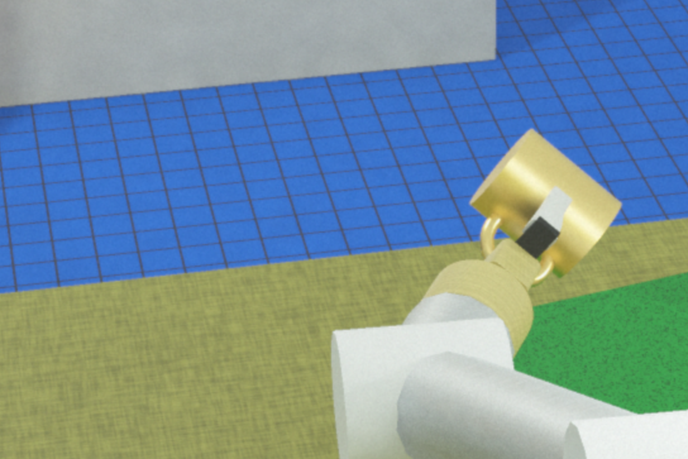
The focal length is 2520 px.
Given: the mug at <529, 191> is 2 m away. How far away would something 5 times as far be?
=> 10 m
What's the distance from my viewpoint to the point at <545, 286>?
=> 2.3 m
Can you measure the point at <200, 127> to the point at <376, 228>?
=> 0.45 m
